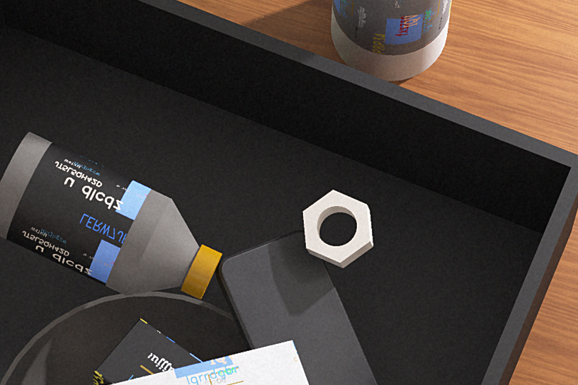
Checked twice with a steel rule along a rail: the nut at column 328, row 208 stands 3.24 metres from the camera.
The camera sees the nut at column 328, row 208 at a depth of 3.24 metres.
